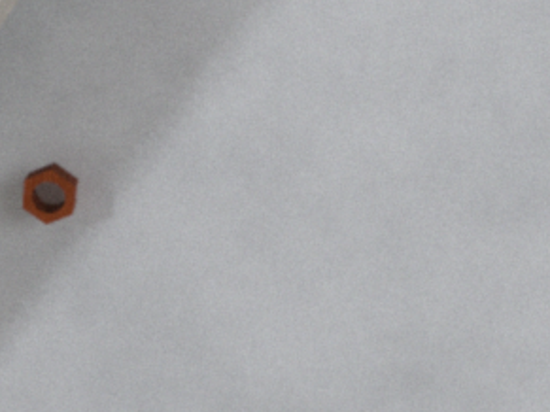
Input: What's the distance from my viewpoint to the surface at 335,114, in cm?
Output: 26.4 centimeters
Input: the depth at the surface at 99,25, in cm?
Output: 24.7 centimeters
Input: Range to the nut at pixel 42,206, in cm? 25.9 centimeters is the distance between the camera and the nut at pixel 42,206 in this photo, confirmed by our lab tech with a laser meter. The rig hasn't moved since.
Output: 25.9 centimeters
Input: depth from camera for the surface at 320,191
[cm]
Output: 27.3 centimeters
